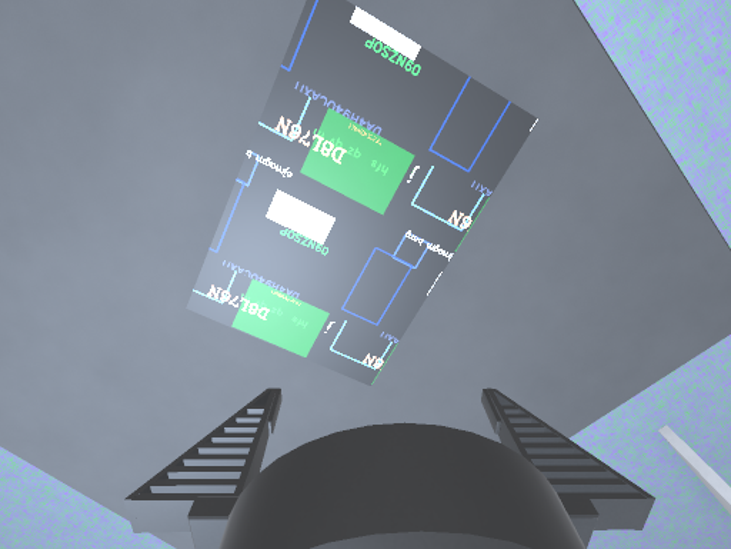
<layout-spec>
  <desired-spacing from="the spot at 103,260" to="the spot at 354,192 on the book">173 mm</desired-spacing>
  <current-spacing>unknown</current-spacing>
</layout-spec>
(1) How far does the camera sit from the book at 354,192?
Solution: 244 mm
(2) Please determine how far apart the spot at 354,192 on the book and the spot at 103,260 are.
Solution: 198 mm
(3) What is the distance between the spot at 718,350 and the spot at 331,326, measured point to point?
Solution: 1552 mm
